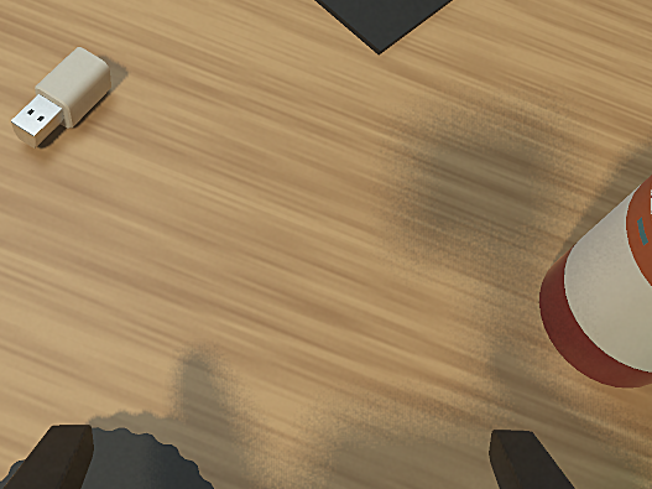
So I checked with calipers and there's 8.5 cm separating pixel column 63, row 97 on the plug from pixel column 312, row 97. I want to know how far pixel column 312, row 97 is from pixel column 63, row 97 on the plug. 8.5 cm
